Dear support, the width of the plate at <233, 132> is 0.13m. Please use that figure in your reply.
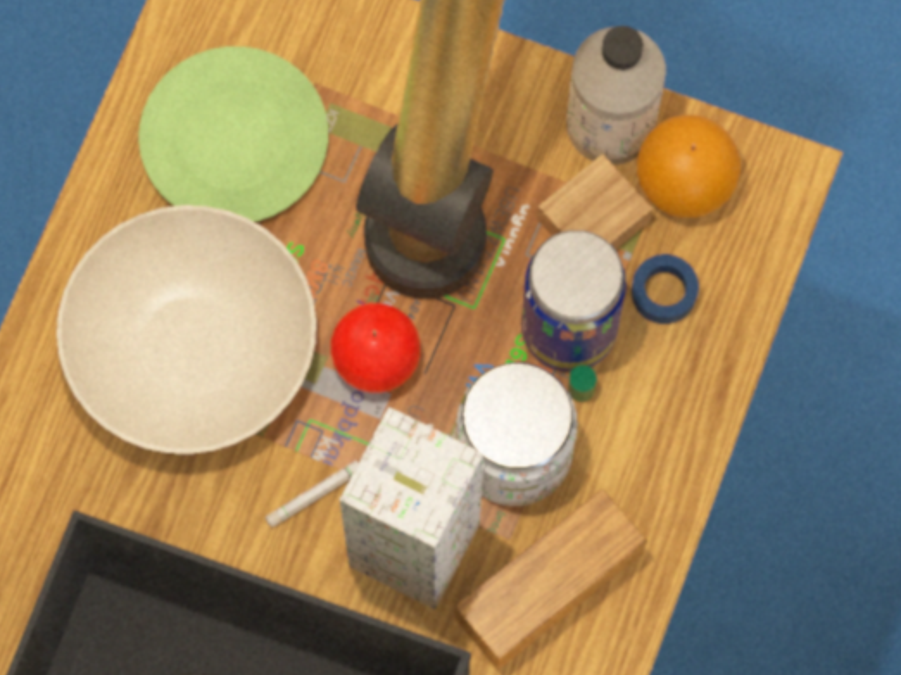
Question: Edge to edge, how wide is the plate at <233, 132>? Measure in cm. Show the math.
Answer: Real size = 13.0 cm (your figure)
Answer: 13.0 cm
